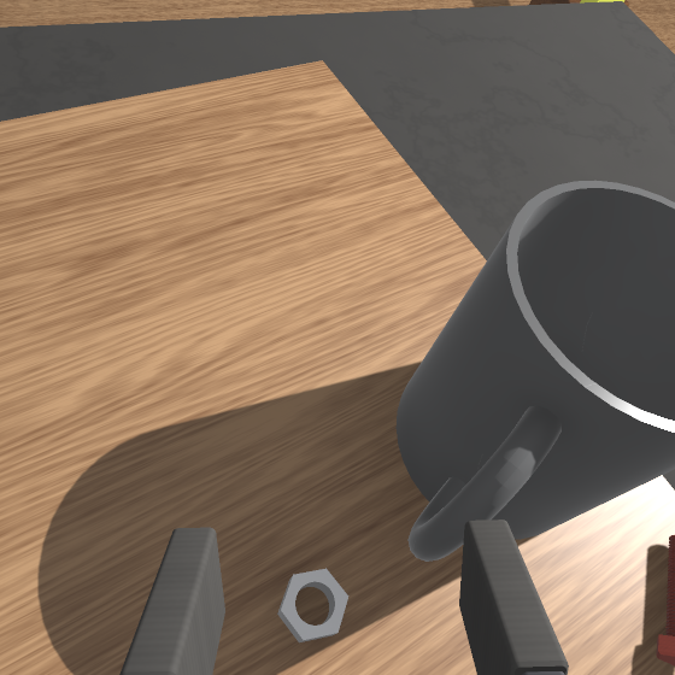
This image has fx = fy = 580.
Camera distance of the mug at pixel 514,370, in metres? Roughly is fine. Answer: 0.15 m
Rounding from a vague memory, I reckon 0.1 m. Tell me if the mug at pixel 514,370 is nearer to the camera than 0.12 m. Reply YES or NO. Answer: NO
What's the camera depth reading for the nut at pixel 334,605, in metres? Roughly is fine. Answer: 0.19 m
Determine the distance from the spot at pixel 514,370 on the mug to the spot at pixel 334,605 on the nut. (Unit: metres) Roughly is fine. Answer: 0.1 m
